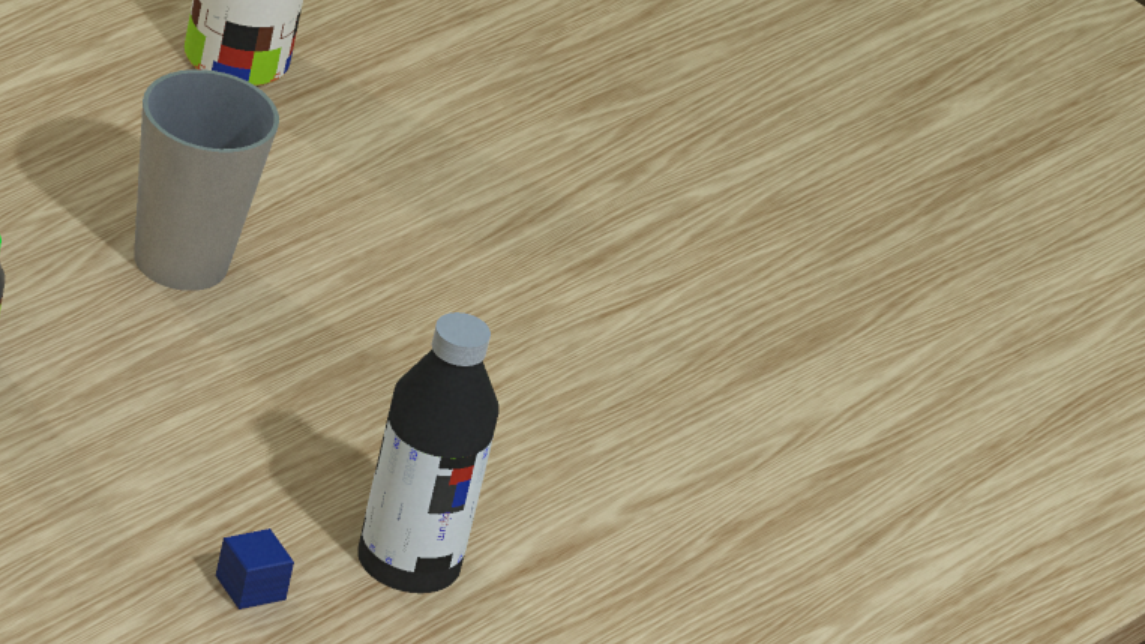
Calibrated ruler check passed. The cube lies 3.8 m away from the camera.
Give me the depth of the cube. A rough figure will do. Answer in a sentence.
It's 3.8 m away.

